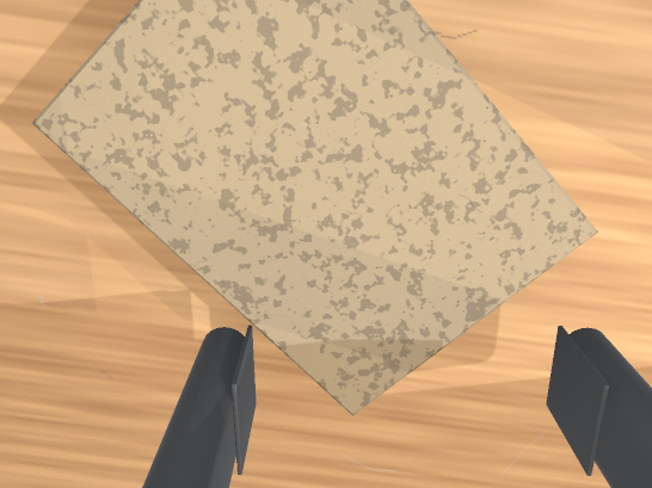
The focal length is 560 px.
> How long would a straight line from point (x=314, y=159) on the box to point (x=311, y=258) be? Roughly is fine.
0.02m.
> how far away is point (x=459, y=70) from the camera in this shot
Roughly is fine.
0.11m.
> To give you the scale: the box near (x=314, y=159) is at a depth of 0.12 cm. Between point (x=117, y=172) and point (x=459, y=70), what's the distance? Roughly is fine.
0.07m.
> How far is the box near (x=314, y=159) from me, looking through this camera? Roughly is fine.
That 0.12 cm doesn't fit this picture. I'd estimate 0.12m.
